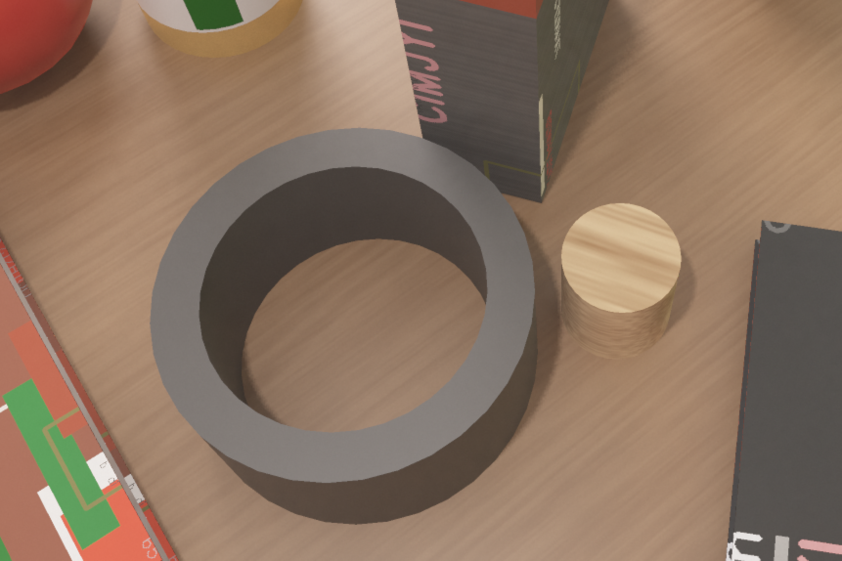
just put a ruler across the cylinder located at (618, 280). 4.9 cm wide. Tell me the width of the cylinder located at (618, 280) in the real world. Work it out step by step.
Actual size = 4.9 cm, as given
Answer: 4.9 cm
